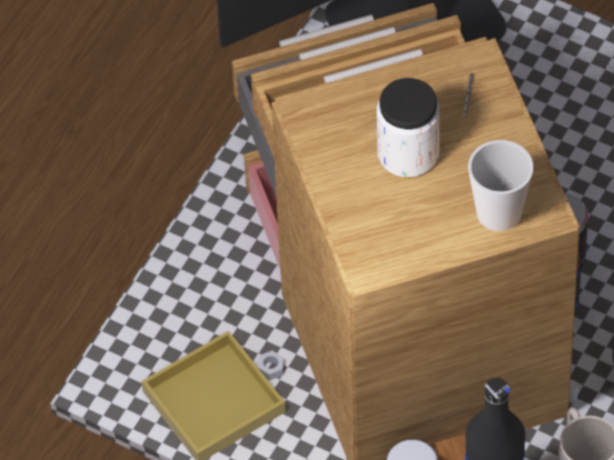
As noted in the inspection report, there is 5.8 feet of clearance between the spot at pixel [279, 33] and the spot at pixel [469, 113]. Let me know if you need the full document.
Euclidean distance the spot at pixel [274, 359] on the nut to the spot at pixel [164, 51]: 4.9 feet
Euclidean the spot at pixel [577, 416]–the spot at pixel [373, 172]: 1.6 feet
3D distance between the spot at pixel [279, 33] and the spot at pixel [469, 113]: 5.8 feet
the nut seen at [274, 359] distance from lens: 18.8 feet
